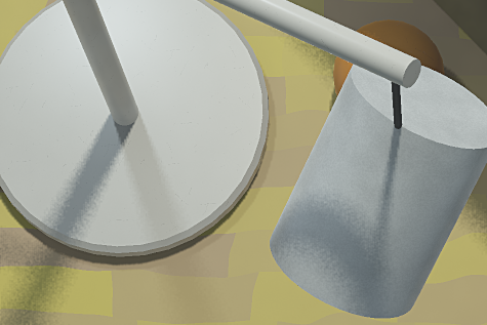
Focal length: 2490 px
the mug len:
114 millimeters
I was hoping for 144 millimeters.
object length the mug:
114 millimeters
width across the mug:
70 millimeters
